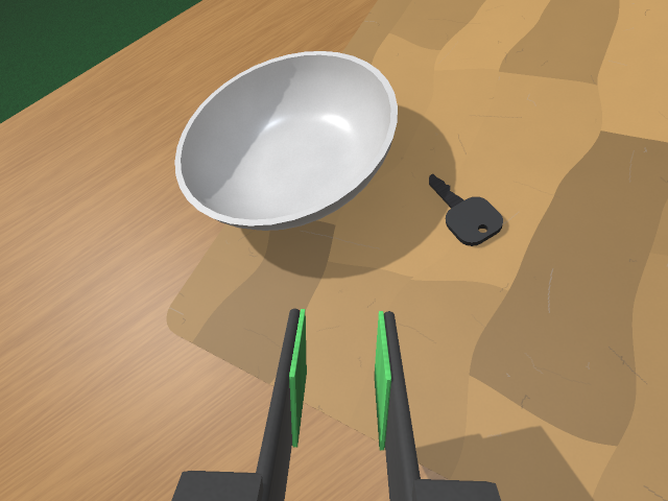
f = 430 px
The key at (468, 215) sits 185 mm from the camera.
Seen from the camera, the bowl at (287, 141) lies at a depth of 233 mm.
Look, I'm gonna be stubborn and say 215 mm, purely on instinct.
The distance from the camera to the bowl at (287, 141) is 233 mm.
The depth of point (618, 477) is 131 mm.
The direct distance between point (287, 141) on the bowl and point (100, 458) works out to 169 mm.
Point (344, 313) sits 179 mm from the camera.
